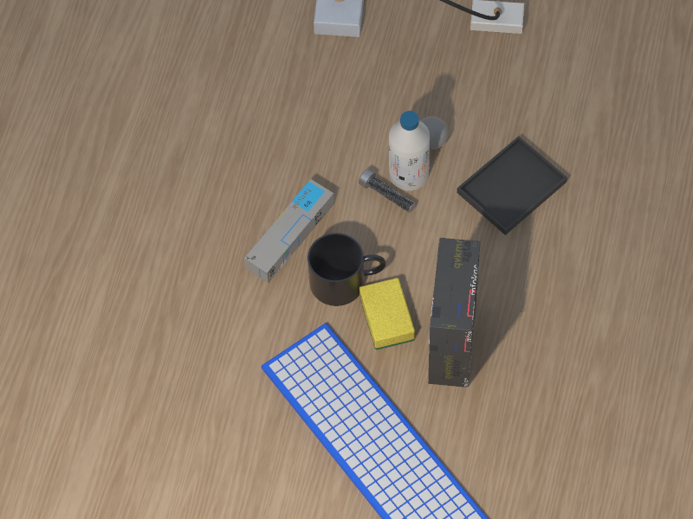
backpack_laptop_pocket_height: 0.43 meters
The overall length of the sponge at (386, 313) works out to 0.11 meters.
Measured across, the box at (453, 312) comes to 0.07 meters.
